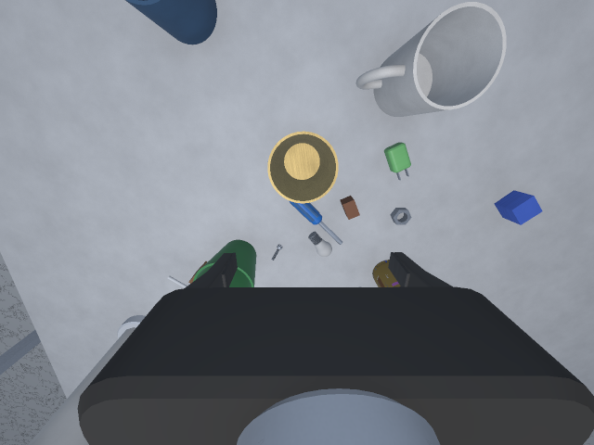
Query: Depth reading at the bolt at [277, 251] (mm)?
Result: 394
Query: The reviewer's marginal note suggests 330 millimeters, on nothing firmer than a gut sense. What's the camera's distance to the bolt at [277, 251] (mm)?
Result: 394
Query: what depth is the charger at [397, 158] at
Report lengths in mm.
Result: 319
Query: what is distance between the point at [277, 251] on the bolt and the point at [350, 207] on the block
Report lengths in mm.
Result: 148
